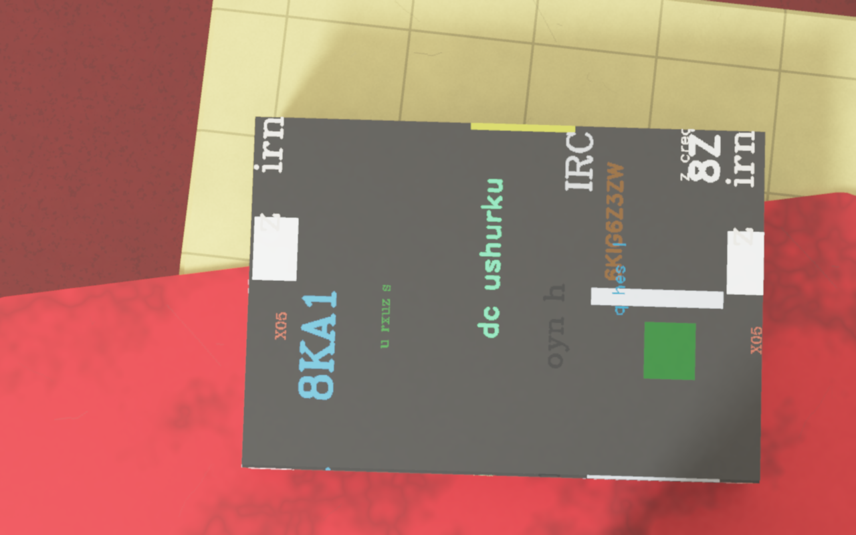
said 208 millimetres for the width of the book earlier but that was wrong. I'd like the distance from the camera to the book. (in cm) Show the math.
True size: about 12.6 cm
Edge pixels: (500, 475), (511, 124)
Size in the image = sqrt((511 - 500)^2 + (475 - 124)^2) = 351 px
Focal length: about 2160 px
Distance = focal length * true size / size in the image = 2160 * 12.6 / 351 = 77.5 cm
